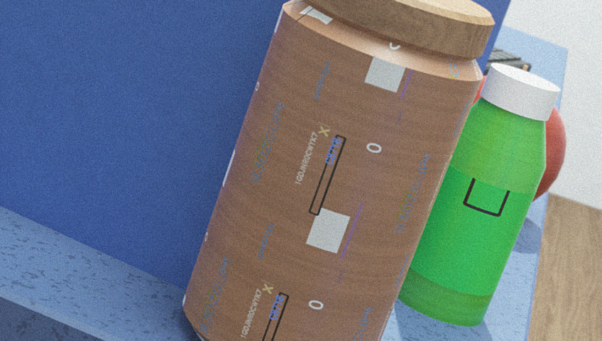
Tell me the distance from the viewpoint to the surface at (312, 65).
412mm
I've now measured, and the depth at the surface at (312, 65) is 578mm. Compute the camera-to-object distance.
578mm
